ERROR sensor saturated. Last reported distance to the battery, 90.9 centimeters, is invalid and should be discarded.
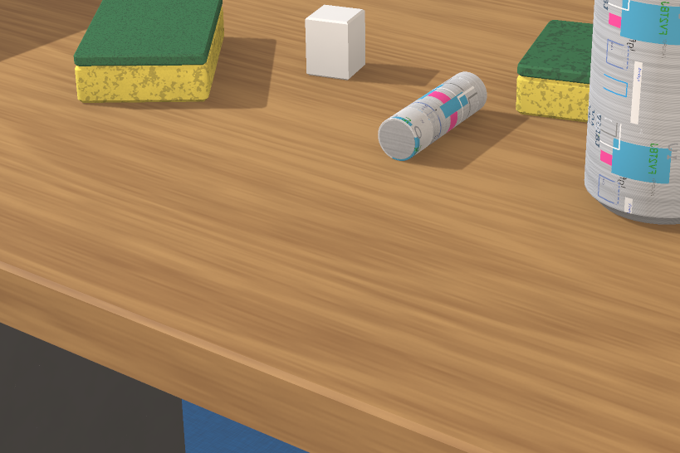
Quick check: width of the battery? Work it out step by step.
Depth ≈ 67.0 cm
Endpoints: (420, 98), (444, 133)
Span in the image = sqrt((444 - 420)^2 + (133 - 98)^2) = 42 px
Focal length ≈ 1430 px
Real span = depth * span in the image / focal length = 67.0 * 42 / 1430 = 2.0 cm
